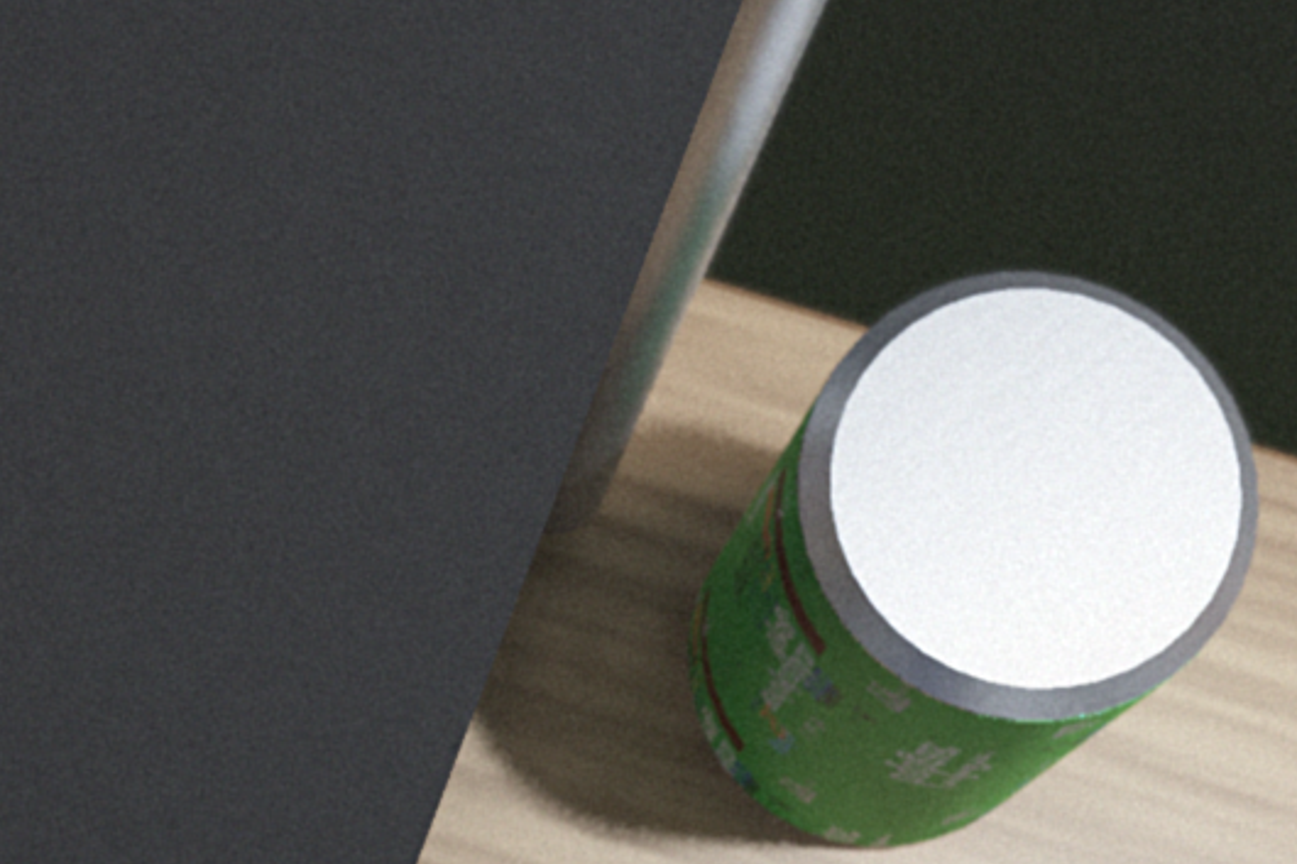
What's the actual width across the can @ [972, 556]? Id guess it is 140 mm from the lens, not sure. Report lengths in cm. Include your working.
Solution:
Depth ≈ 49.5 cm
Edges: (827, 380), (1093, 734)
Apparent size = √((1093 − 827)² + (734 − 380)²) = 443 px
Focal length ≈ 3460 px
Real size = depth × apparent size / focal length = 49.5 × 443 / 3460 = 6.3 cm
